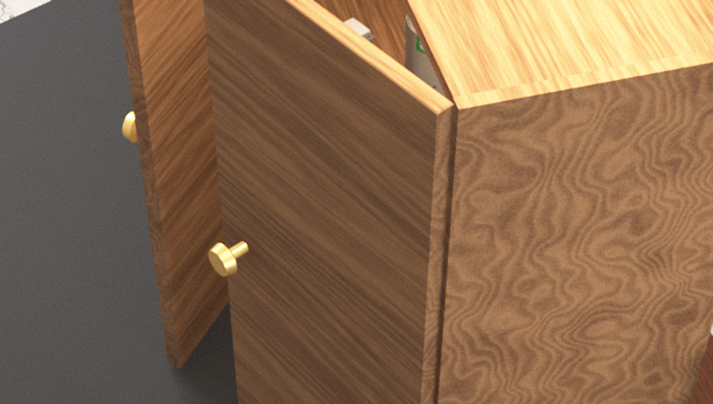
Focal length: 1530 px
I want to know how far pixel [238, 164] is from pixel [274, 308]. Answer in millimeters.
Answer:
144 millimeters
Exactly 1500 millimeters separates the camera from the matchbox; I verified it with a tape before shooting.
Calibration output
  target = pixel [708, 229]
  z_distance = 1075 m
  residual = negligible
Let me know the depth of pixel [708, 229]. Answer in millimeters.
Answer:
1075 m can't be right. It looks like about 1075 millimeters.
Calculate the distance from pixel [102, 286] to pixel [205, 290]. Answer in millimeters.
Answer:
145 millimeters
